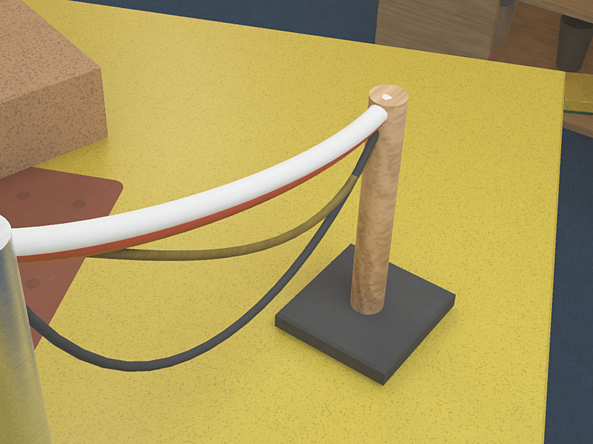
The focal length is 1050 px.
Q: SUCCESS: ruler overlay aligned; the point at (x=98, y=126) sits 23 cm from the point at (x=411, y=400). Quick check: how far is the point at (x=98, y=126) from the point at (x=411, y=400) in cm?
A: 23 cm
